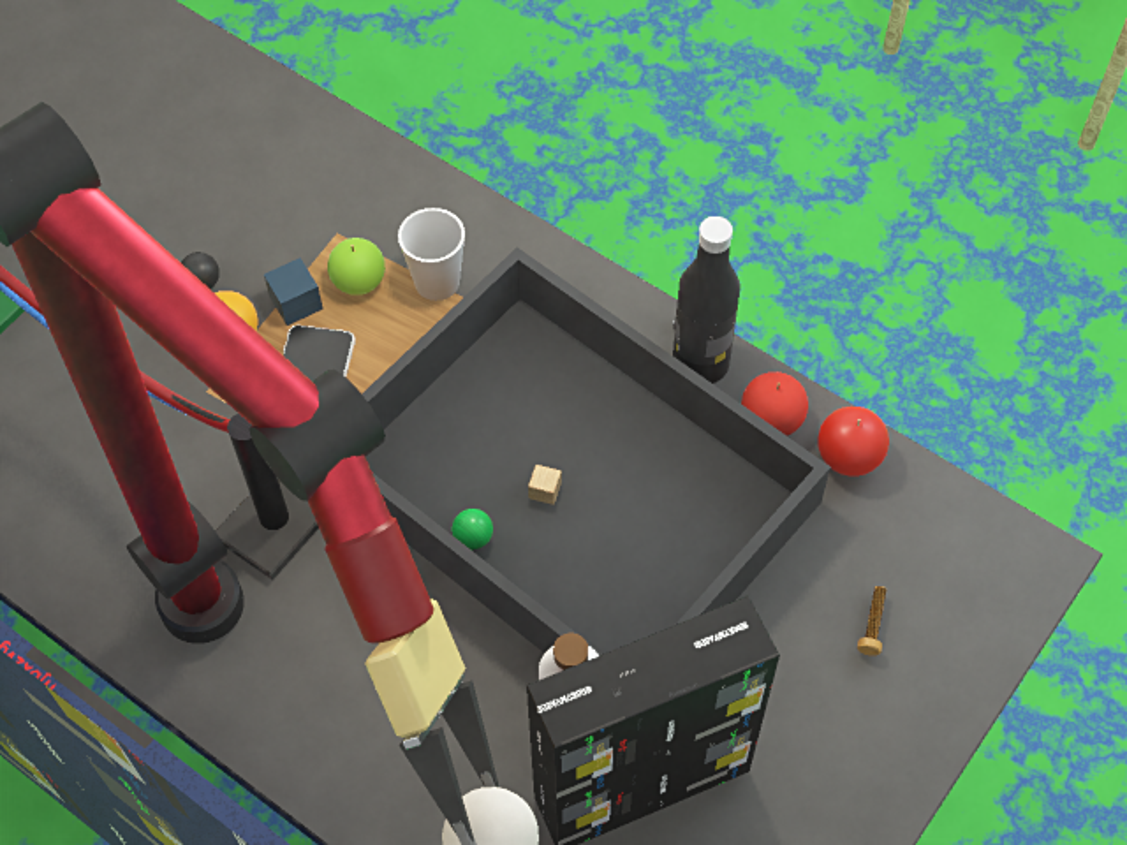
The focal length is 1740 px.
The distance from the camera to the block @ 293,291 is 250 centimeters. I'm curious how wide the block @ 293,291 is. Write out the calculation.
Depth ≈ 250.0 cm (given)
Opposite edges: (274, 300), (314, 282)
Size in the image = √((314 - 274)² + (300 - 282)²) = 44 px
Real size = depth × size in the image / focal length = 250.0 × 44 / 1740 = 6.3 cm
